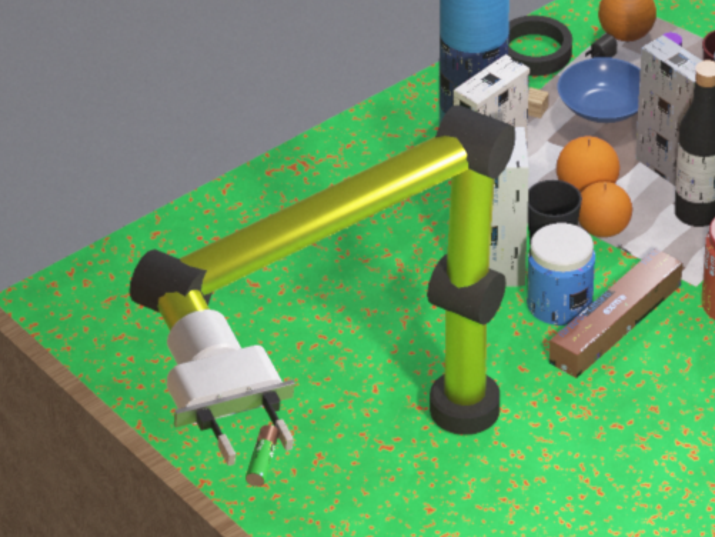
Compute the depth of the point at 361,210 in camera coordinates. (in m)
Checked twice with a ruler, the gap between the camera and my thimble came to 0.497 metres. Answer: 3.8 m
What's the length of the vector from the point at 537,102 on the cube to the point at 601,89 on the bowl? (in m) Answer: 0.1 m
